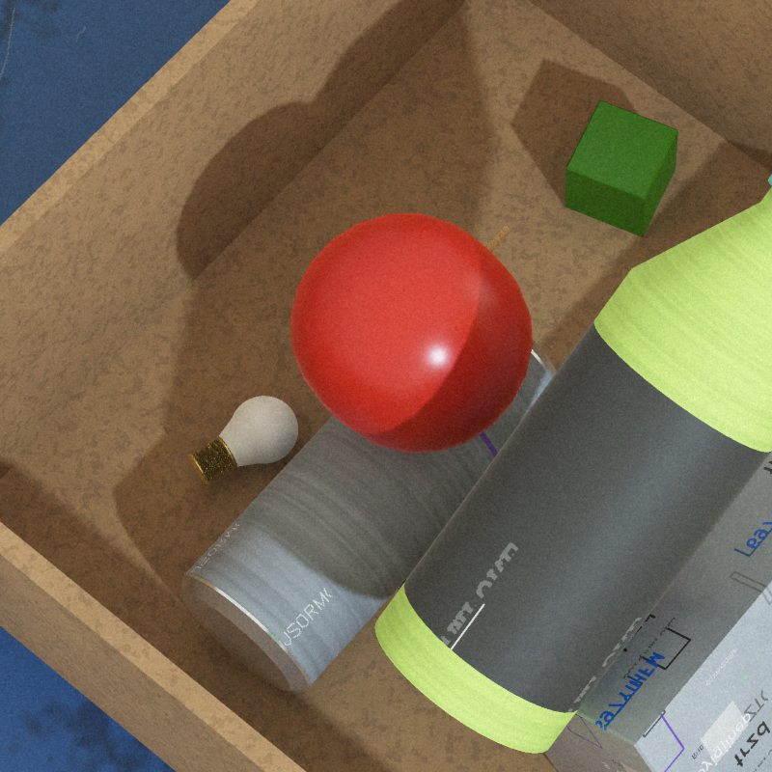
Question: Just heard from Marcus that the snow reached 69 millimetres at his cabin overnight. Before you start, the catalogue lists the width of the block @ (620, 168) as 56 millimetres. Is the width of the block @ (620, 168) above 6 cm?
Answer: No.

